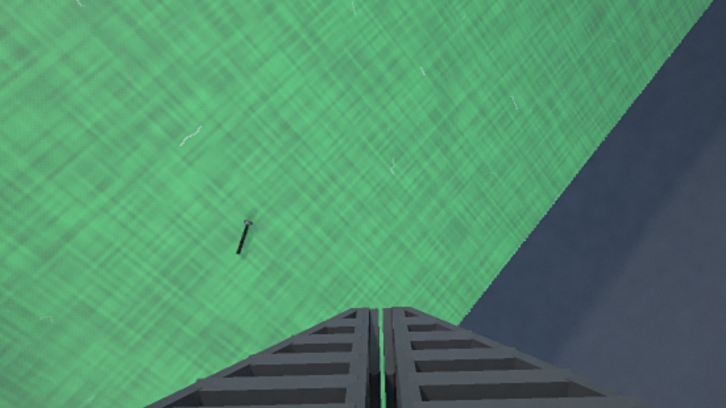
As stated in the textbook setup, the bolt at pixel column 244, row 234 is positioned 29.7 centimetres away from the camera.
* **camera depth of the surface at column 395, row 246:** 34.6 centimetres.
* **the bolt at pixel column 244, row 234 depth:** 29.7 centimetres.
